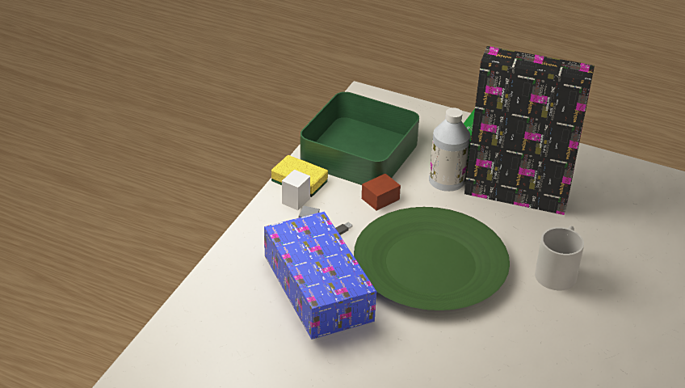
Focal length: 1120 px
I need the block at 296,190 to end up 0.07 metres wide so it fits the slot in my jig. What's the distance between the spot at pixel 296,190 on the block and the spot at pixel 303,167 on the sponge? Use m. Approximately 0.09 metres.
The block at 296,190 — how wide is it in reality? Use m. 0.05 metres
